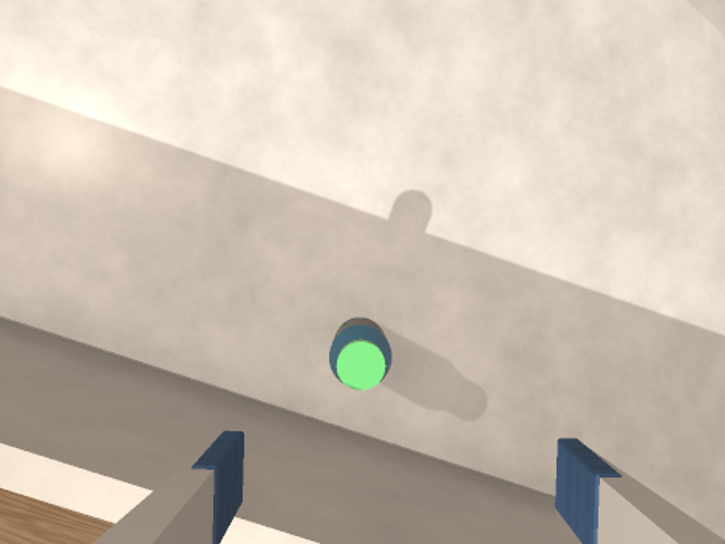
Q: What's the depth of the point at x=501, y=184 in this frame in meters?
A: About 0.488 metres.
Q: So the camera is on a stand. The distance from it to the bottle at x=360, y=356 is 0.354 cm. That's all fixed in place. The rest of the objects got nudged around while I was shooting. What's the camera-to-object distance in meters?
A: Roughly 0.354 metres. The 0.354 cm figure must have the wrong number or unit.
